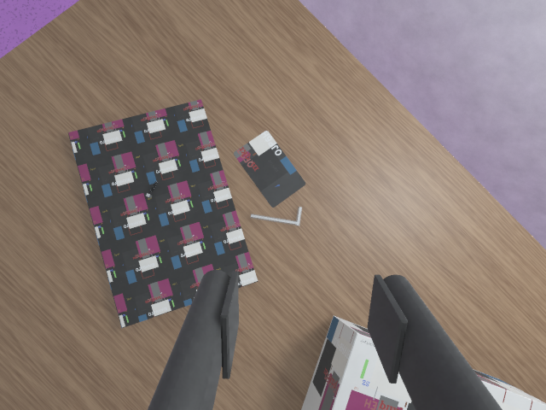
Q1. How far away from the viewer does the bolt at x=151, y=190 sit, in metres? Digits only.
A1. 0.374

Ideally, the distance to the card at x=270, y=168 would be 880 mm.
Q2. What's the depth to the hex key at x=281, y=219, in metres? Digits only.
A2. 0.4

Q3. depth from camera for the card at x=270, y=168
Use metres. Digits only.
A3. 0.41

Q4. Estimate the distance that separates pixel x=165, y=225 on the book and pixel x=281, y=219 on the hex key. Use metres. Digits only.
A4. 0.138

